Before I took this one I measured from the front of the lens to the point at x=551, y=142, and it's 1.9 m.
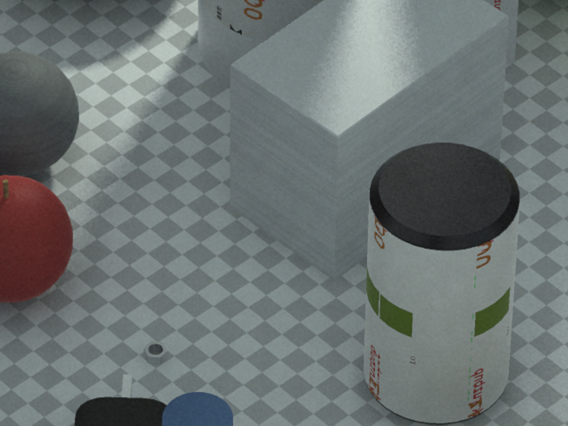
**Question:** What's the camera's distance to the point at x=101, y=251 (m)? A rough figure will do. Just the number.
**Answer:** 1.9

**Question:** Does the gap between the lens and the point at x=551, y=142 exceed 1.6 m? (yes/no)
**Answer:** yes

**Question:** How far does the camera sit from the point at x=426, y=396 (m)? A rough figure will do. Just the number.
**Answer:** 1.8

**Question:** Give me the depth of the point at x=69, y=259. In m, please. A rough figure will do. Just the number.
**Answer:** 1.8

